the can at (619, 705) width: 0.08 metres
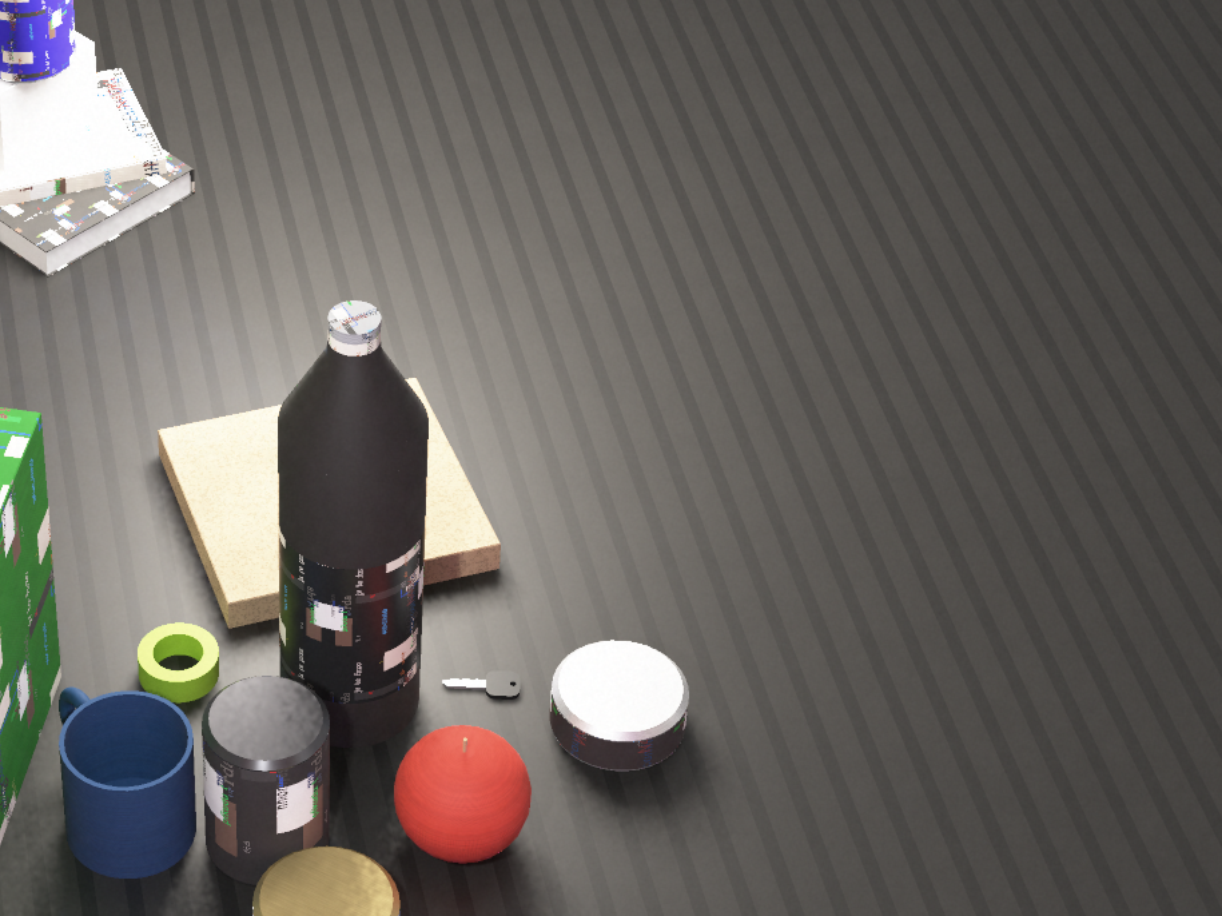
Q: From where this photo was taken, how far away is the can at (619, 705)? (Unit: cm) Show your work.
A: Real size: about 8.0 cm (as stated)
Endpoints: (550, 705), (687, 705)
Size in the image = 687 - 550 = 137 px
Focal length: about 3030 px
Depth = focal length * real size / size in the image = 3030 * 8.0 / 137 = 176.9 cm
